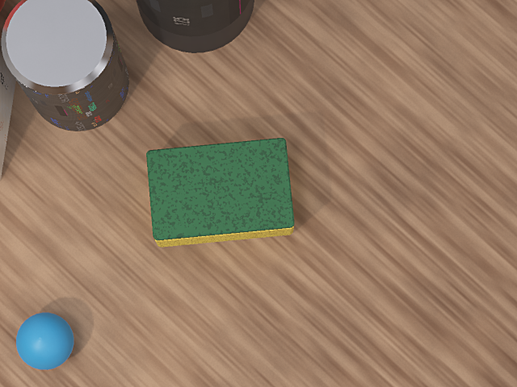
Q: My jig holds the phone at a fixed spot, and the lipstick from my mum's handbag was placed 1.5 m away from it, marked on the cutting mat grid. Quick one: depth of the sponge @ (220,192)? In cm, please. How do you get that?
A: Physical span ≈ 6.9 cm
Endpoints: (215, 143), (224, 240)
Span in the image = √((224 - 215)² + (240 - 143)²) = 97 px
Focal length ≈ 1280 px
Depth = focal length × physical span / span in the image = 1280 × 6.9 / 97 = 91.1 cm
